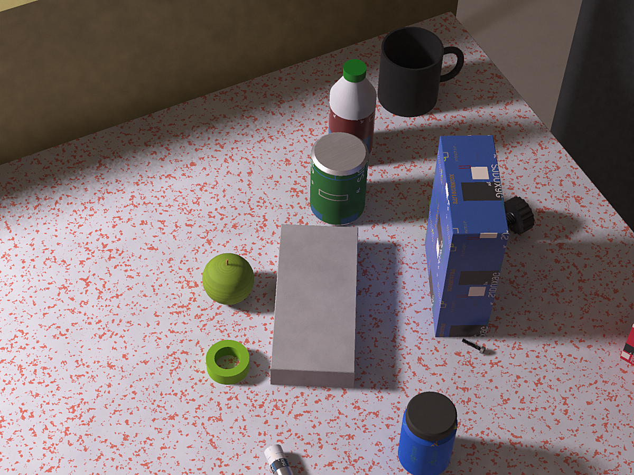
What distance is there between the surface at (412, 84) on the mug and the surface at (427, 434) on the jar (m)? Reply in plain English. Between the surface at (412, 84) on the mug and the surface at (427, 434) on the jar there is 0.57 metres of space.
The straight-line distance between the surface at (412, 84) on the mug and the surface at (427, 434) on the jar is 0.57 metres.
